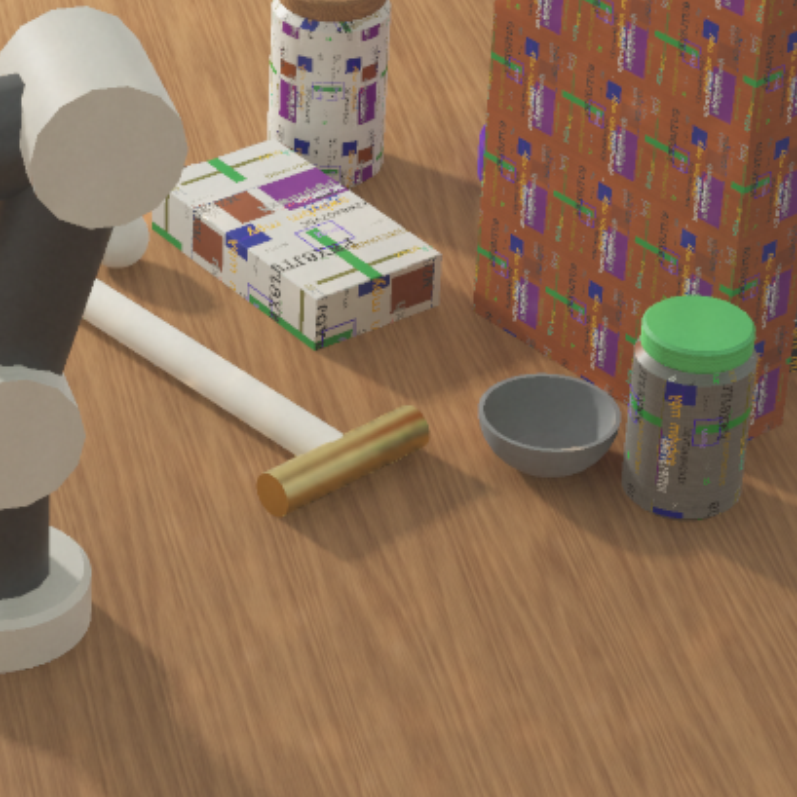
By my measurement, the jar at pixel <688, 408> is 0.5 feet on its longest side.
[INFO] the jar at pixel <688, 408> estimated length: 0.5 feet
